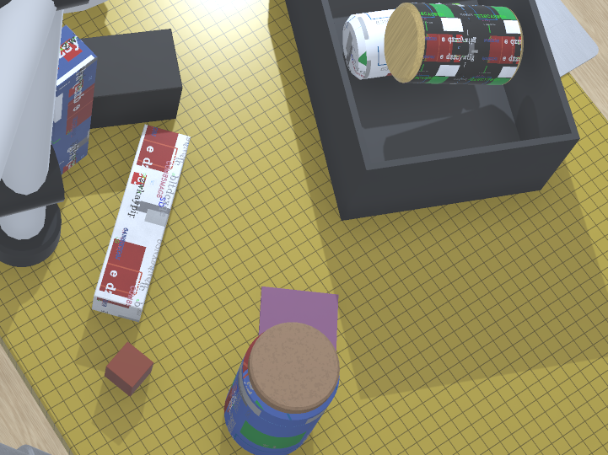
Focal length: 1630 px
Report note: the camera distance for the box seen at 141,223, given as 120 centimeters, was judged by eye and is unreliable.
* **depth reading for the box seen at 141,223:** 148 centimeters
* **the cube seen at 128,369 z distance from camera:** 143 centimeters
